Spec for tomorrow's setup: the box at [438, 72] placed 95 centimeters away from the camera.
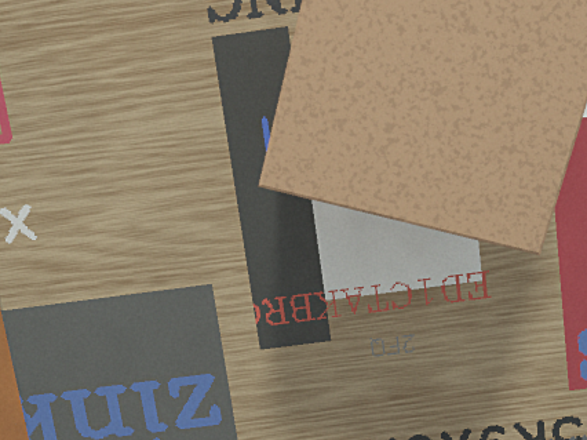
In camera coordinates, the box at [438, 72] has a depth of 18 centimeters.
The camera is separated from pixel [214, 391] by 29 centimeters.
